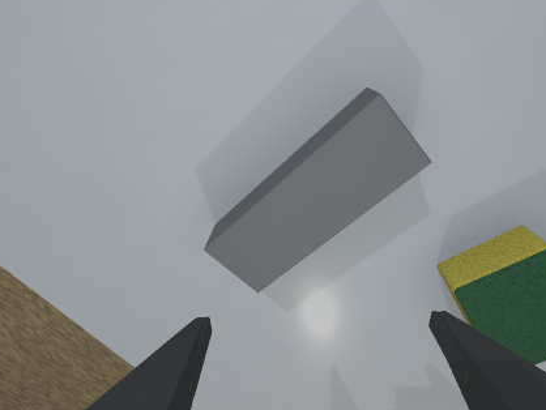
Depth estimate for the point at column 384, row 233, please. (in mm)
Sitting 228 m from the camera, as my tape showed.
Roughly 228 mm. The 228 m figure must have the wrong number or unit.
